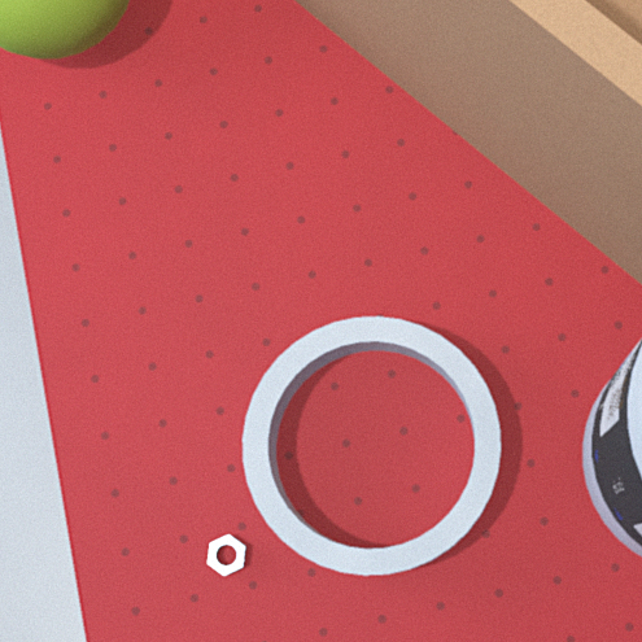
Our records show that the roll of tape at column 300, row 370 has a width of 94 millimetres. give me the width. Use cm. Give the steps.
Real size ≈ 9.4 cm (as stated)
So the width is 9.4 cm.
